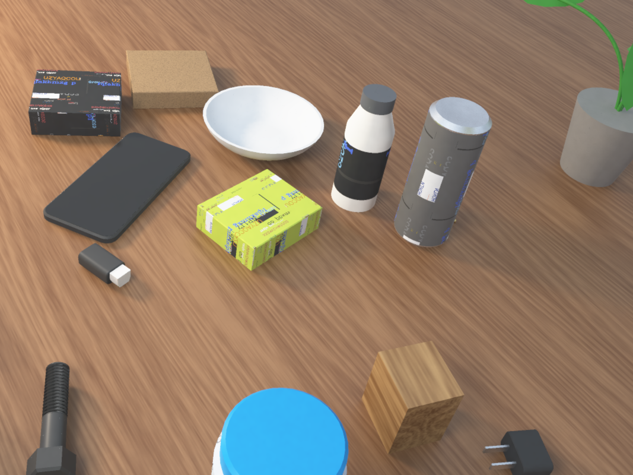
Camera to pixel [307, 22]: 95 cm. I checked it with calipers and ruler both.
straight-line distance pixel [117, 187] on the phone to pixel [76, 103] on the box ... 12 cm.
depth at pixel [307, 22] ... 95 cm.
